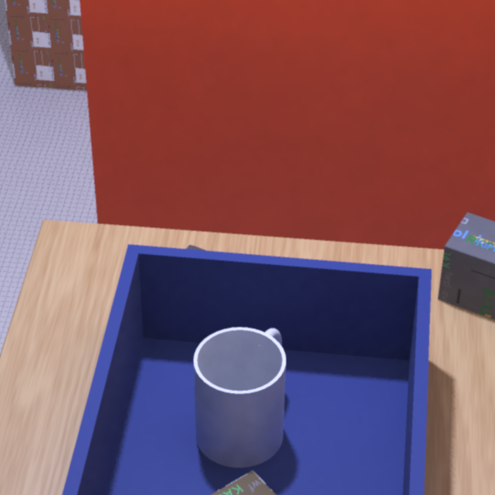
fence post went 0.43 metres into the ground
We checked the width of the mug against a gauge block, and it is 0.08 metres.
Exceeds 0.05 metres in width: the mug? Yes.
